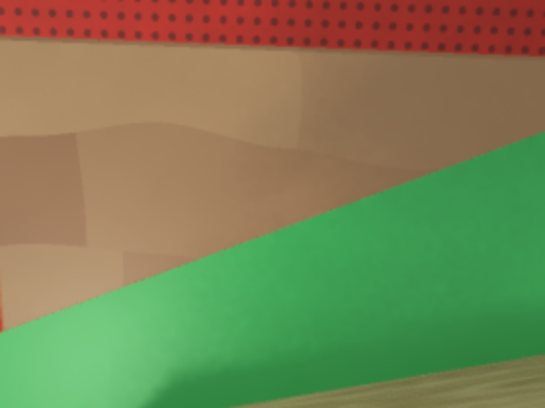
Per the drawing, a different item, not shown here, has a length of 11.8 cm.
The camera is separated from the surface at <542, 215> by 27.7 cm.
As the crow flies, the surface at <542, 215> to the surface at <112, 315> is 20.3 cm.
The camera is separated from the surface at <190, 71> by 26.8 cm.
